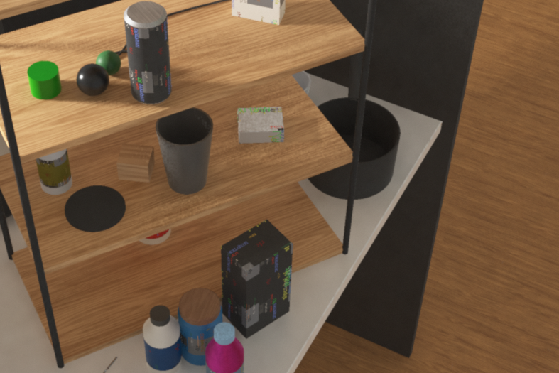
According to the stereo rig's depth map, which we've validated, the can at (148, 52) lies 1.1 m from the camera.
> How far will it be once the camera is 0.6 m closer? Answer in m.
0.5
